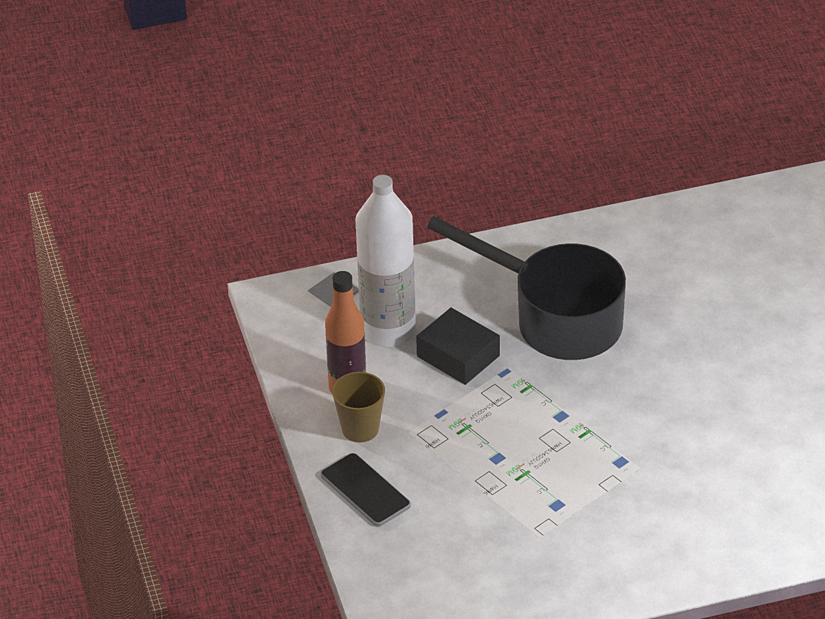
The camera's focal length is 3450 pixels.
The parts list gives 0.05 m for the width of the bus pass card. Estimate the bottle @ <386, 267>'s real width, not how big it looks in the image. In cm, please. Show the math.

Distance ≈ 533.6 cm
Edge pixels: (358, 262), (413, 259)
Size in the image = √((413 − 358)² + (262 − 259)²) = 55 px
True size = distance × size in the image ÷ focal length = 533.6 × 55 ÷ 3450 = 8.5 cm
